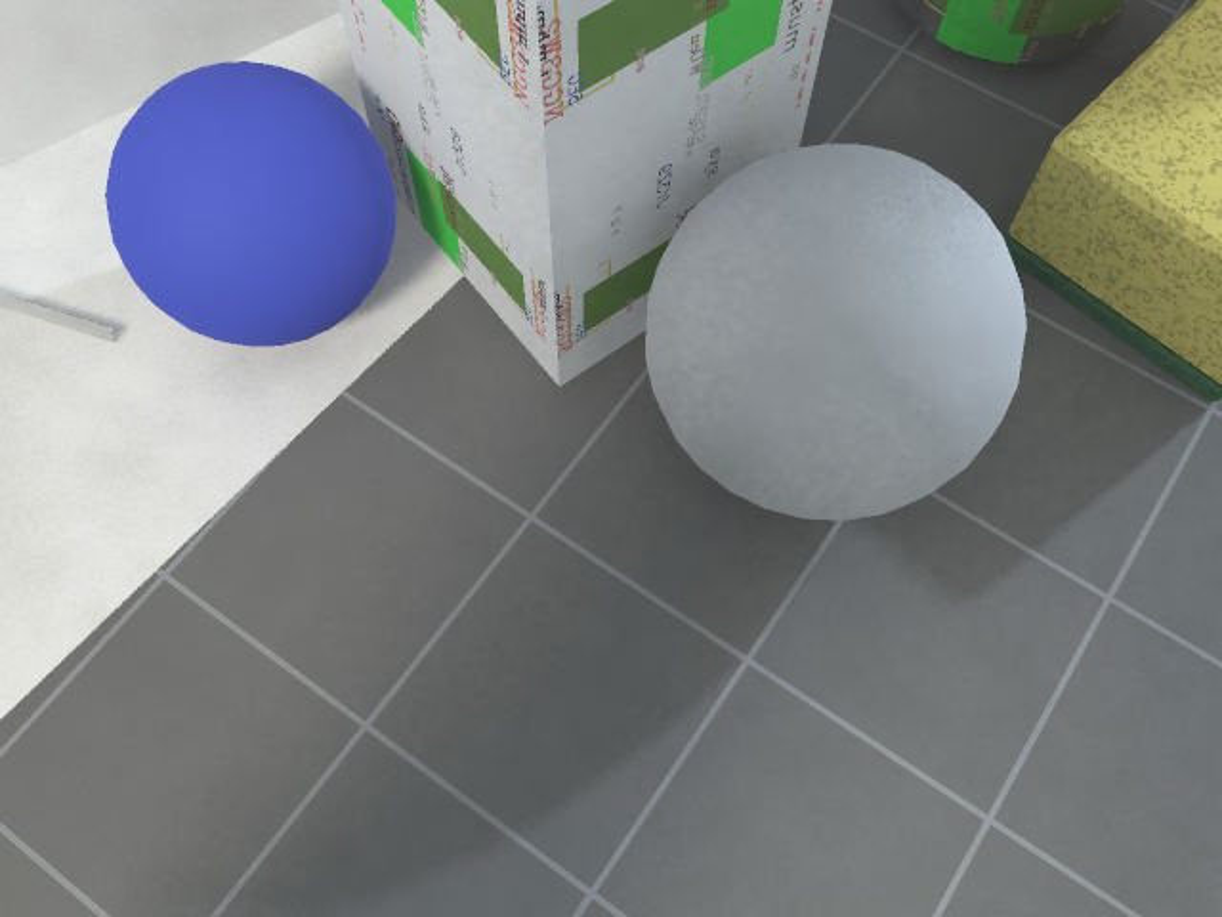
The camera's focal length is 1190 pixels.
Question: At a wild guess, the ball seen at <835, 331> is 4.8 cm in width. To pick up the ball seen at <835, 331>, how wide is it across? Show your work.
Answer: Depth ≈ 20.9 cm
Endpoints: (648, 318), (1021, 345)
Size in pixels = √((1021 - 648)² + (345 - 318)²) = 374 px
Real size = depth · size in pixels / focal length = 20.9 · 374 / 1190 = 6.6 cm
